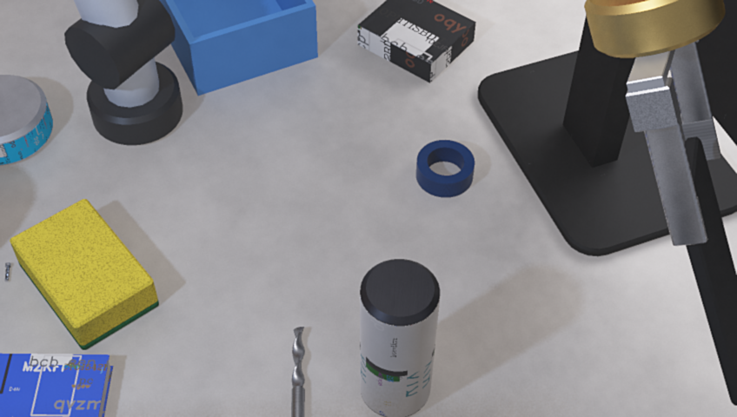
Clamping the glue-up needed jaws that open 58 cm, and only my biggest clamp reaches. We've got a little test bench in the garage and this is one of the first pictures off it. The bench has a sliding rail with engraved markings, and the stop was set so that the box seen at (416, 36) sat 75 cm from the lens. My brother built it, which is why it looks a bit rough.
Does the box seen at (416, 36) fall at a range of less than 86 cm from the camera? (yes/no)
Yes.
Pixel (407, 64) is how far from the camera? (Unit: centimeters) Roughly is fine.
75 cm.
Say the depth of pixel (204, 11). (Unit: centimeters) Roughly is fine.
79 cm.
